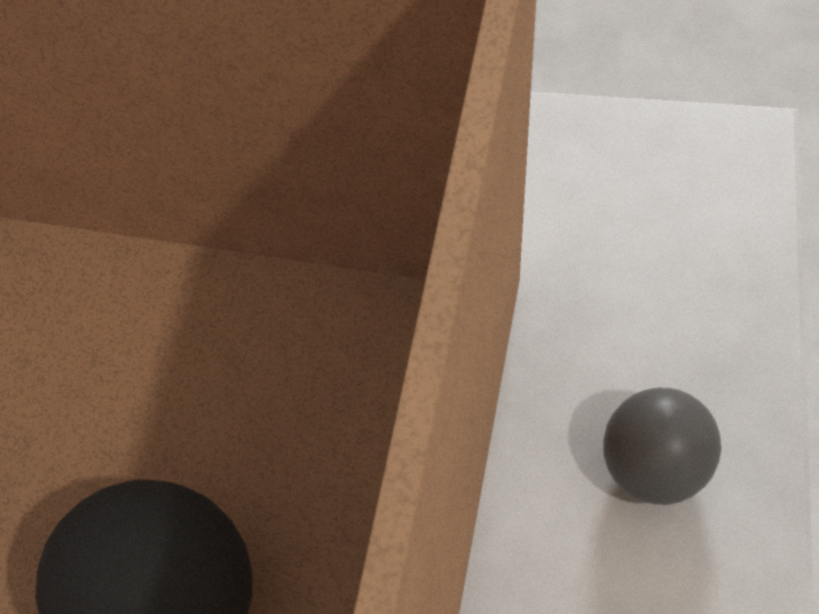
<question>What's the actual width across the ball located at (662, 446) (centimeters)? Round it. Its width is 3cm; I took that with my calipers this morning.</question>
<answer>3cm</answer>
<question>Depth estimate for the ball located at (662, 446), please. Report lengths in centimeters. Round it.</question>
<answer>37cm</answer>
